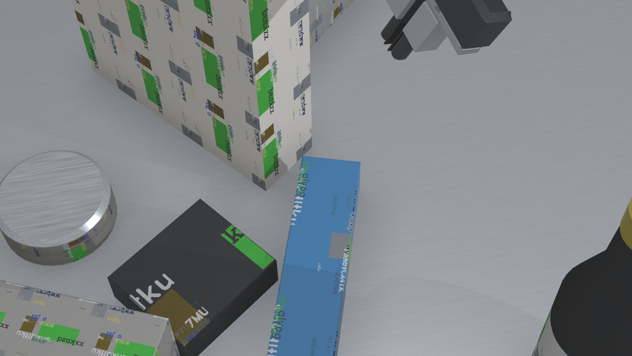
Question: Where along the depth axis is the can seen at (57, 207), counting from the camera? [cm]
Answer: Approximately 69.3 cm.

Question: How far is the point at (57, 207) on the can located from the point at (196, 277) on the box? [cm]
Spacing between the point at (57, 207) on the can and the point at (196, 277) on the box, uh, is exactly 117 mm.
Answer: It comes to 11.7 cm.

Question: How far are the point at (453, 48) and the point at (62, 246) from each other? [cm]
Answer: It comes to 36.5 cm.

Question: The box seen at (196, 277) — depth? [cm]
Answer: It's 66.4 cm away.

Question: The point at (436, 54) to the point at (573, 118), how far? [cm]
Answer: Straight line: 12.7 cm.

